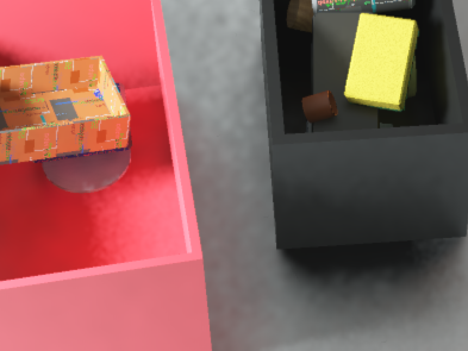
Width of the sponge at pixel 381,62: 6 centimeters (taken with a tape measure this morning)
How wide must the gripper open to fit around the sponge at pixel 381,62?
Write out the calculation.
Actual span = 6.0 cm, as given
There's nothing to calculate: the width is 6.0 cm.
